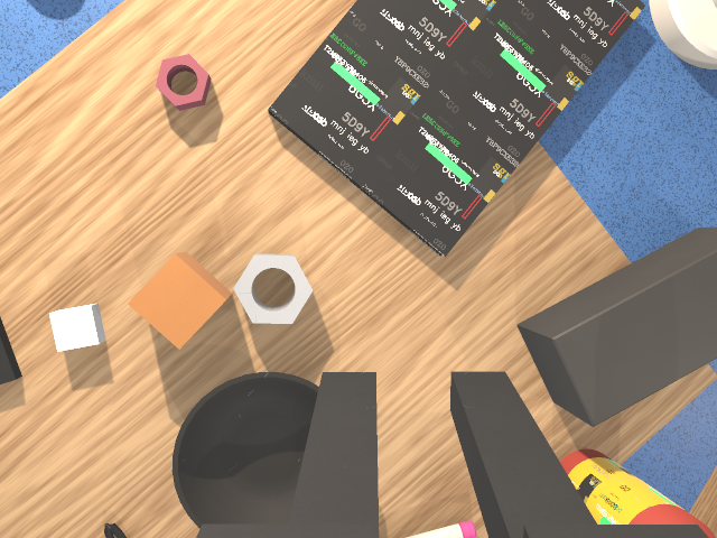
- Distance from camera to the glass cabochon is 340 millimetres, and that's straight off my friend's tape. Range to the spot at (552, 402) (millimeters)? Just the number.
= 384
